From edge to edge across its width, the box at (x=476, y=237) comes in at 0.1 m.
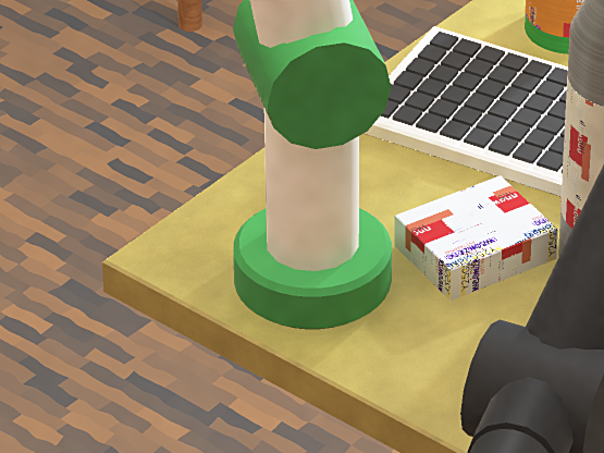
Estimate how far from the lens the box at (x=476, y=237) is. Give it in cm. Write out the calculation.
Real size: about 10.0 cm, as given
Opposite edges: (412, 262), (538, 212)
Size in the image = sqrt((538 - 412)^2 + (262 - 212)^2) = 136 px
Focal length: about 3320 px
Depth = focal length * real size / size in the image = 3320 * 10.0 / 136 = 244.1 cm
